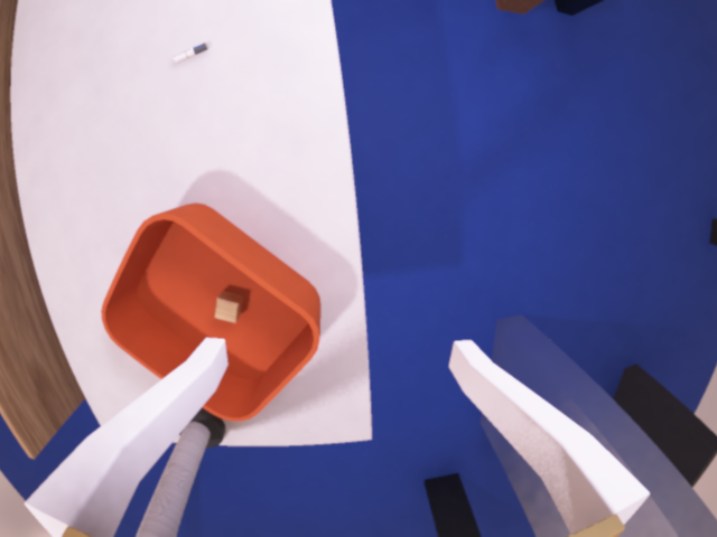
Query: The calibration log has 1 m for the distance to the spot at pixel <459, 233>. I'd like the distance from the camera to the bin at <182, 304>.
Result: 0.291 m.
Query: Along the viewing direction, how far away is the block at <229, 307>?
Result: 0.274 m.
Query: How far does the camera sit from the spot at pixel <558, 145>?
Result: 0.941 m.
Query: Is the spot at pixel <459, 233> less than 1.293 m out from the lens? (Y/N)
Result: Y.
